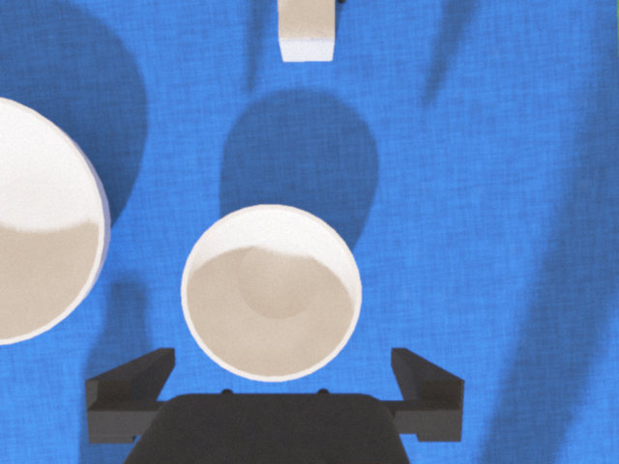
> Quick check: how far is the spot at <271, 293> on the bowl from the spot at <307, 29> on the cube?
Straight line: 176 millimetres.
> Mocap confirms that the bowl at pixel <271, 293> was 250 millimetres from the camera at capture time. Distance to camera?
I'll go with the given 250 millimetres.
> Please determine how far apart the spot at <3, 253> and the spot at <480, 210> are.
Straight line: 341 millimetres.
